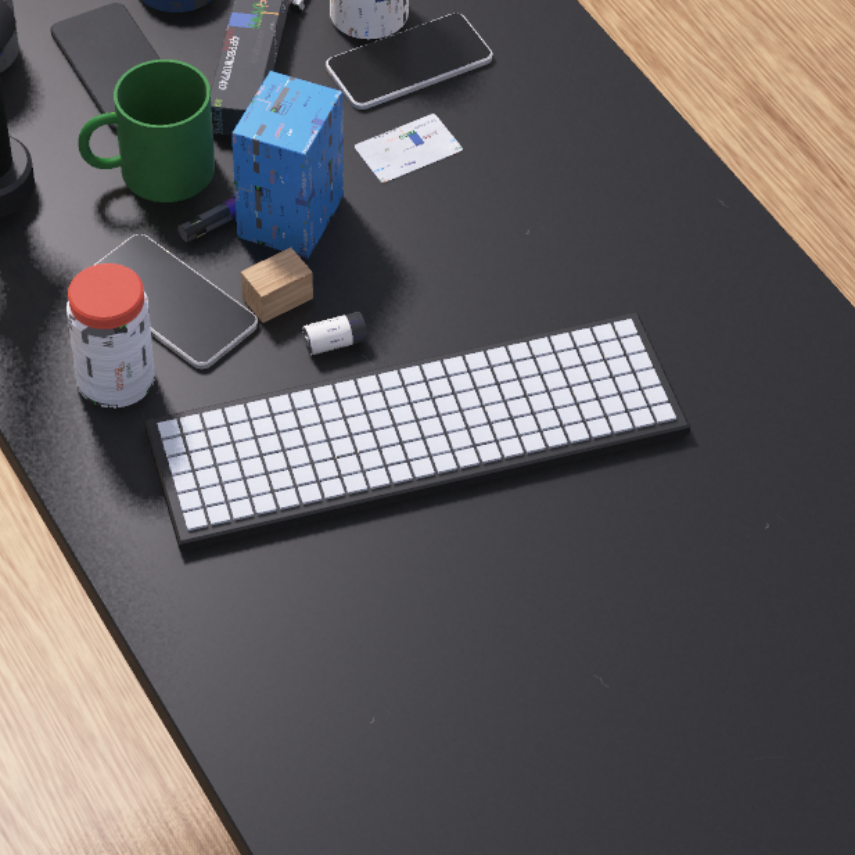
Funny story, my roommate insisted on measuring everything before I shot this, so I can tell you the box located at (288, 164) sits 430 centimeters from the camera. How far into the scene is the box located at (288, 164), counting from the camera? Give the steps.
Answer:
Depth ≈ 430.0 cm (your figure)
Answer: 430.0 cm
